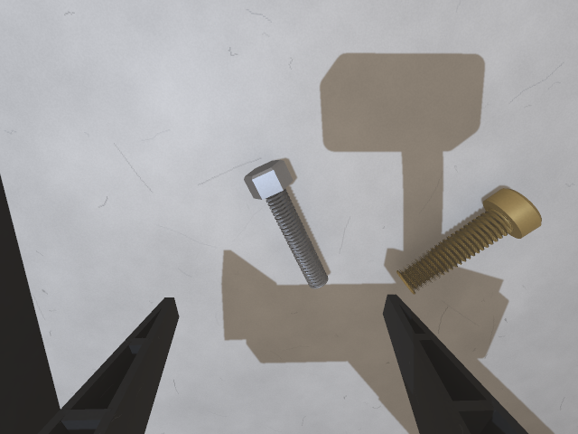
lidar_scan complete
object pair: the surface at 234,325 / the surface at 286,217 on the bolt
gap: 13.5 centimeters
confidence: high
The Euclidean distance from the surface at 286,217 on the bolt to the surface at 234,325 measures 13.5 centimeters.
